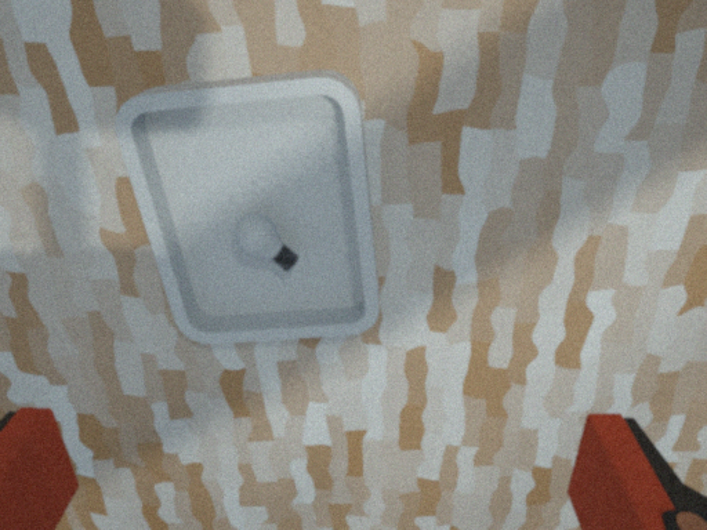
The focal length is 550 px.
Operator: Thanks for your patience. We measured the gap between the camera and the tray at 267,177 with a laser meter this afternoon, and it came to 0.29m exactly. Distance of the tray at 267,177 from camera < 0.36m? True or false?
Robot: True.
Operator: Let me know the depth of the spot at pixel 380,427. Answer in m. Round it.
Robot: 0.38m.
